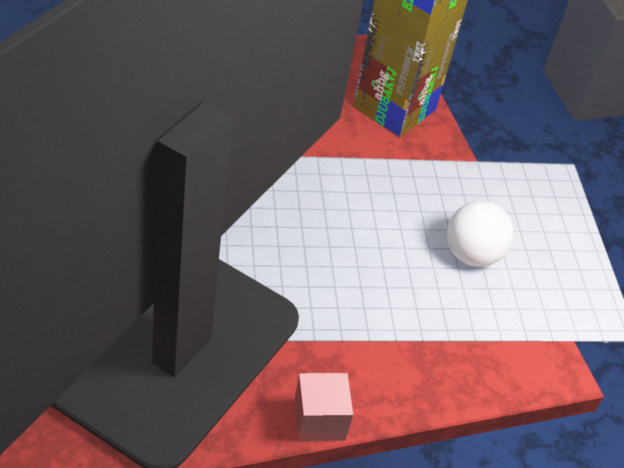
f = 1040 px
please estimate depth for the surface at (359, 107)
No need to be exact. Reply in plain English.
I'd estimate 120 cm.
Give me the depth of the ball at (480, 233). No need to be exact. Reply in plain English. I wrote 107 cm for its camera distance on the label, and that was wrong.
The ball at (480, 233) sits about 102 cm away.
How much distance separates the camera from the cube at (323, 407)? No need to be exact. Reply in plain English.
The cube at (323, 407) sits about 88 cm away.
